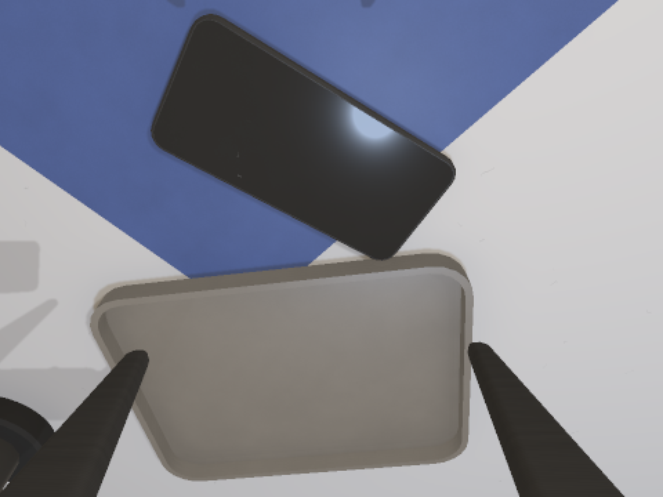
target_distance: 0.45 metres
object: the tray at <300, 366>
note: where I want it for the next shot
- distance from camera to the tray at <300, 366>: 0.35 metres
